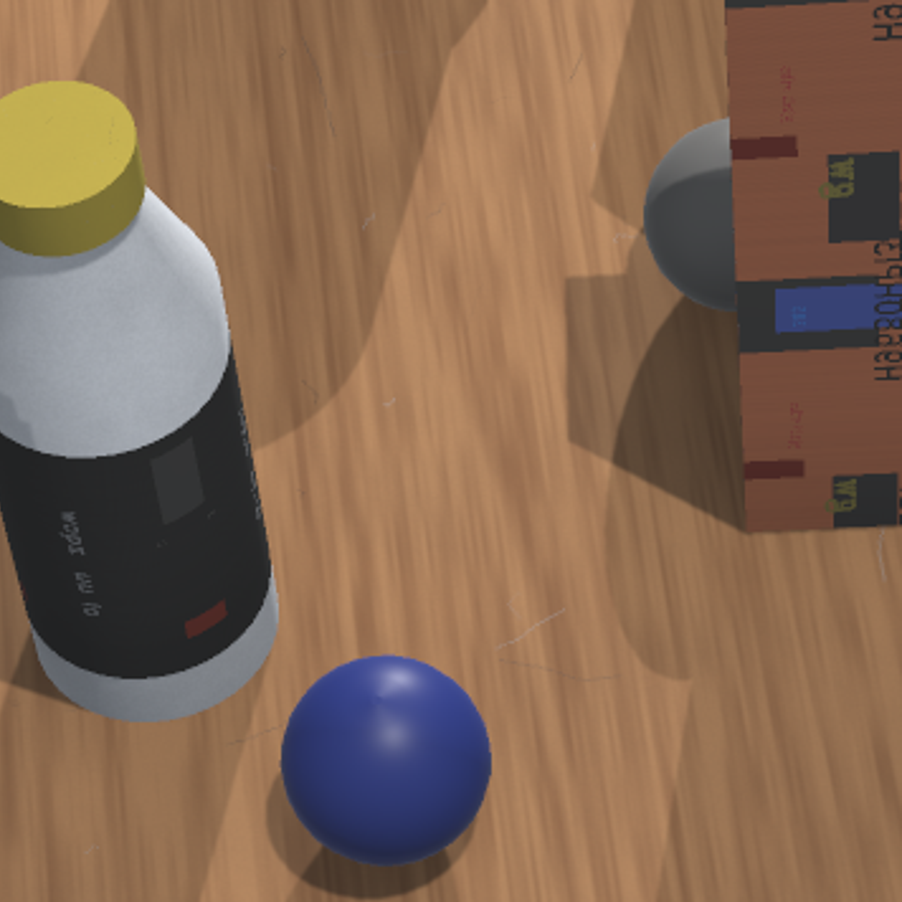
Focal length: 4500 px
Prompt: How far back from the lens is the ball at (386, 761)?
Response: About 32.8 in.

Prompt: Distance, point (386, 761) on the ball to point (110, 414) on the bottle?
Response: About 3.3 in.

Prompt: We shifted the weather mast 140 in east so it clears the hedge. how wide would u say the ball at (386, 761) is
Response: About 1.5 in.

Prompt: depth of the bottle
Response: About 32 in.

